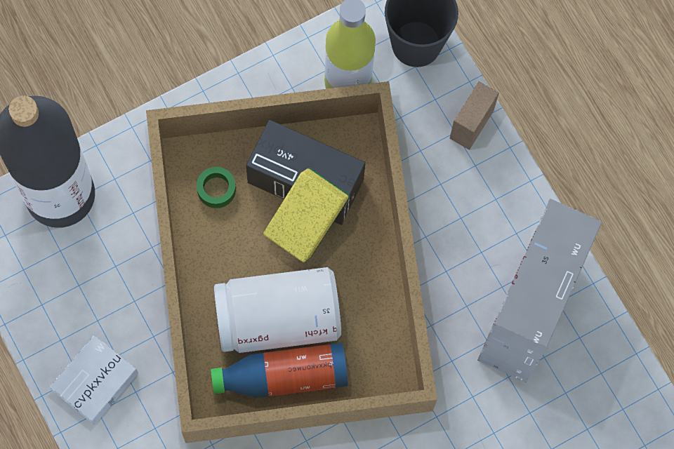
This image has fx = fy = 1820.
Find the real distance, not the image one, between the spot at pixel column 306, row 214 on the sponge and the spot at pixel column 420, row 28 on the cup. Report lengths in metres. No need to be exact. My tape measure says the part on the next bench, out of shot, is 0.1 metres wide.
0.3 metres
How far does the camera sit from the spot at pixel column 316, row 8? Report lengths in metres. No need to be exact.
3.3 metres
